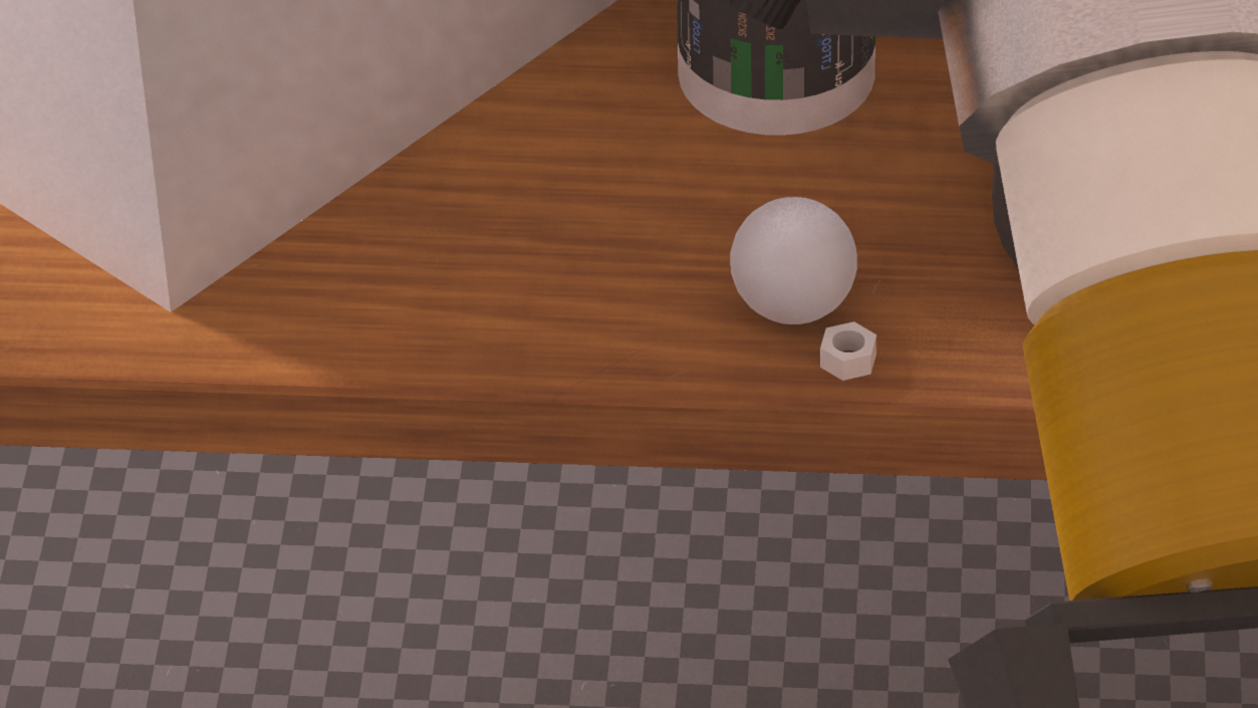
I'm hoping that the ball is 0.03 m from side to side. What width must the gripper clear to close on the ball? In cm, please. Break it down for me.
Depth ≈ 142.9 cm
Edges: (748, 305), (837, 216)
Apparent span = √((837 - 748)² + (305 - 216)²) = 126 px
Focal length ≈ 4590 px
Real span = depth · apparent span / focal length = 142.9 · 126 / 4590 = 3.9 cm
